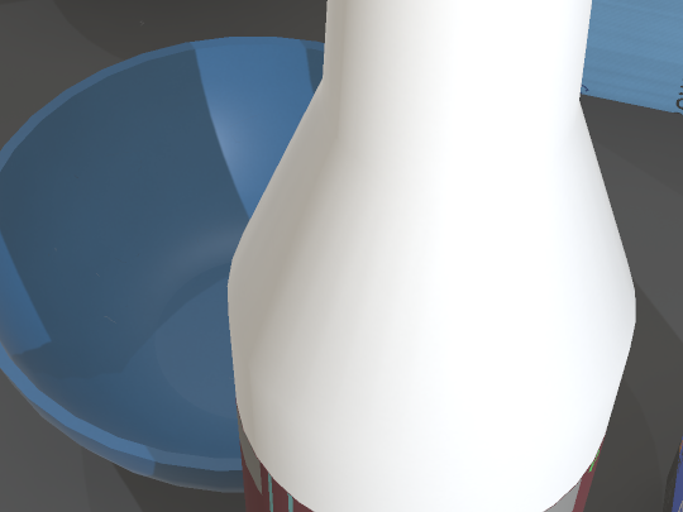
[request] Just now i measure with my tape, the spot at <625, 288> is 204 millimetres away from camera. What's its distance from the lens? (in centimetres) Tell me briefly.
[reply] 20.4 cm.
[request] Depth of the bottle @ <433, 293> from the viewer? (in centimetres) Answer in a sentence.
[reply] That's 18 cm.
